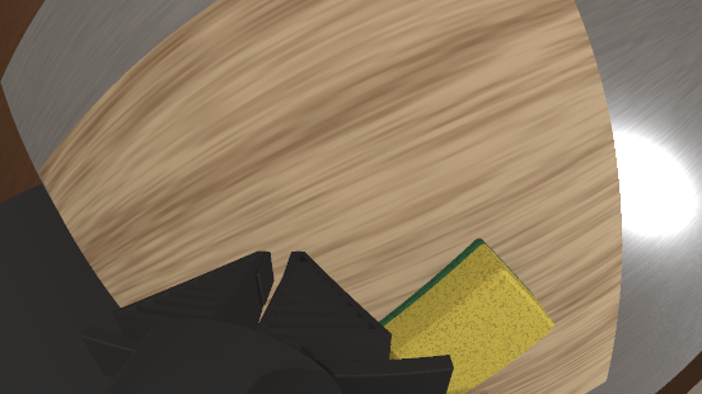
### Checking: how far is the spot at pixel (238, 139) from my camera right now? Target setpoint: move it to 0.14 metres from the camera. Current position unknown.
about 0.147 metres

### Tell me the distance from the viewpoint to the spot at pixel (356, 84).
about 0.138 metres

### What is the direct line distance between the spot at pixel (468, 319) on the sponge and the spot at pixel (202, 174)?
about 0.154 metres

